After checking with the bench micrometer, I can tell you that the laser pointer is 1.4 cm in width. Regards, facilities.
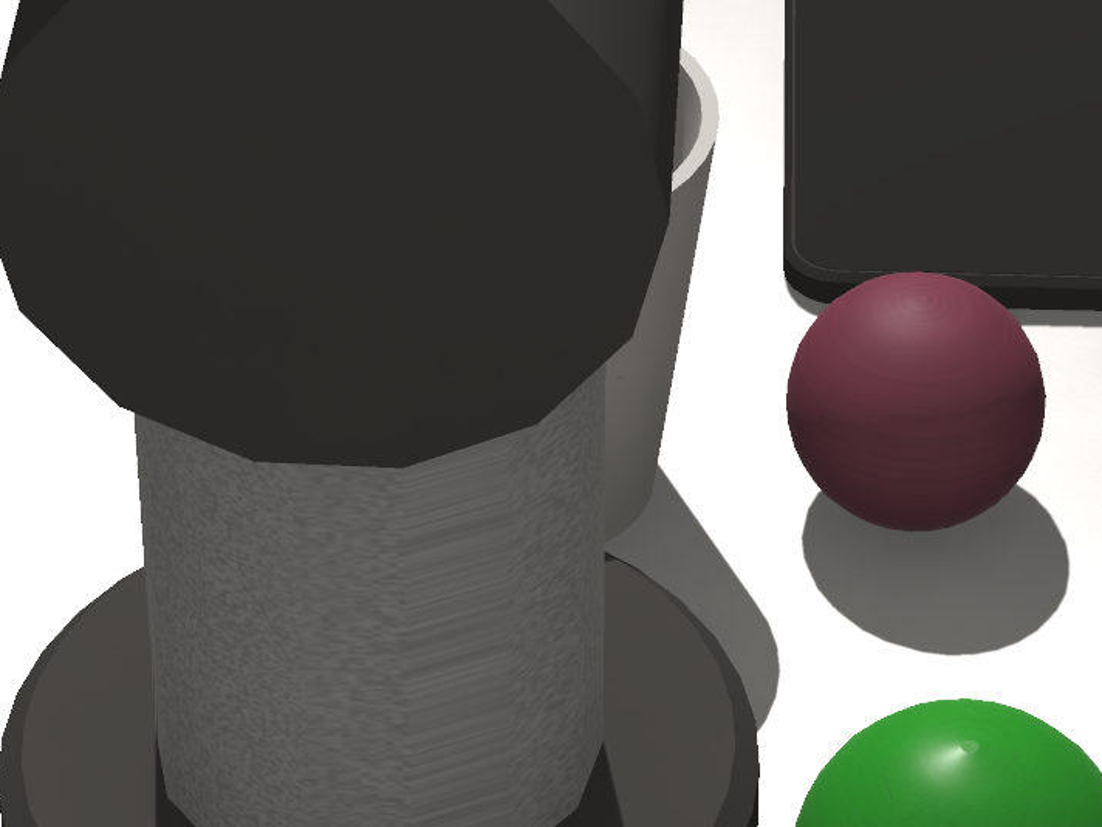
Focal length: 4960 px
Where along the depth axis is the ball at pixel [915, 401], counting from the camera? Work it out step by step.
Real span ≈ 4.6 cm
Edge pixels: (787, 401), (1045, 401)
Span in the image = 1045 − 787 = 258 px
Distance from the camera = focal length × real span / span in the image = 4960 × 4.6 / 258 = 88.4 cm
